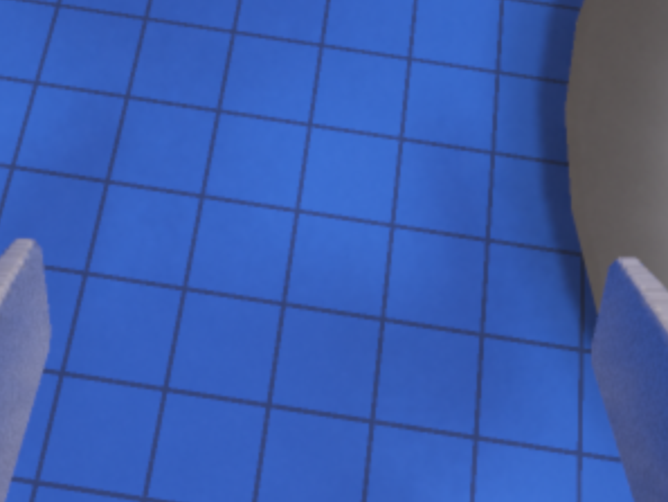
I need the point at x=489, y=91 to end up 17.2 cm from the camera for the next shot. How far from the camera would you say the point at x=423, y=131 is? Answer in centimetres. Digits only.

23.6

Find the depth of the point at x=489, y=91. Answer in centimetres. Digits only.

24.1

